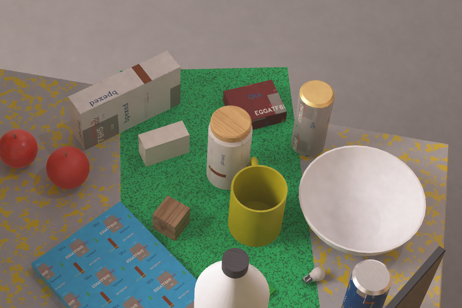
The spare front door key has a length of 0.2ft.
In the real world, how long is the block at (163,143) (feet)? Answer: 0.3ft
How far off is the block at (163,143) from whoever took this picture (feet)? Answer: 4.9ft
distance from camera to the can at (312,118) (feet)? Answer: 4.8ft
